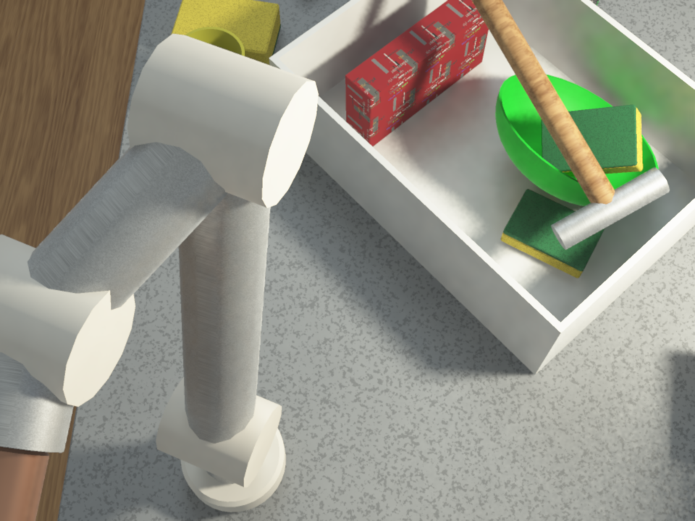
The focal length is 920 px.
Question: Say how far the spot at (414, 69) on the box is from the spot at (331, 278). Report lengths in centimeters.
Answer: 23.6 cm

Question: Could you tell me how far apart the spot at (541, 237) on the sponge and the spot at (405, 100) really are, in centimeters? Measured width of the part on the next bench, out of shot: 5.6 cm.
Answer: 21 cm

